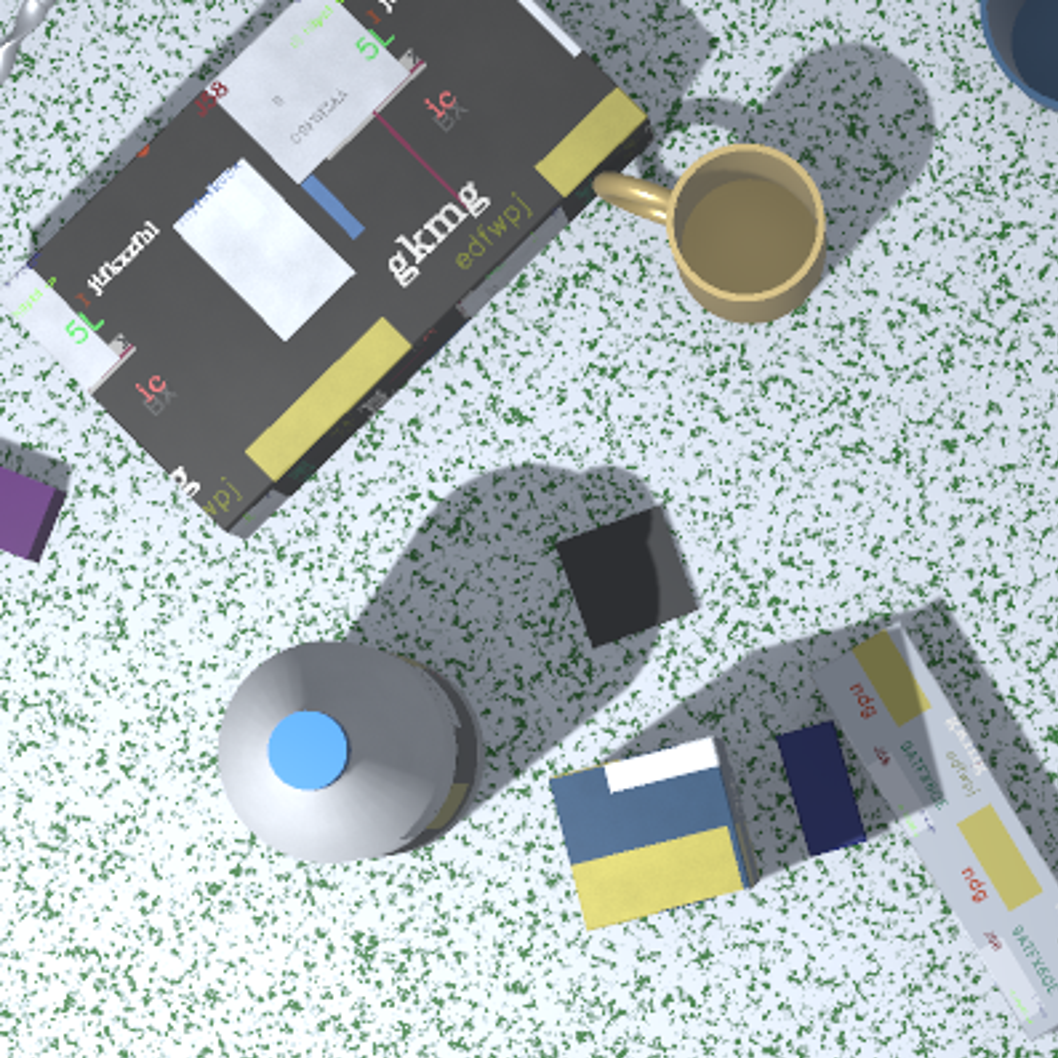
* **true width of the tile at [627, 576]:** 0.05 m
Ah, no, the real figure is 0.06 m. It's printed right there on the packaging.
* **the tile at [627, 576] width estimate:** 0.06 m
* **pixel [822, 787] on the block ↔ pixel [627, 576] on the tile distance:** 0.16 m
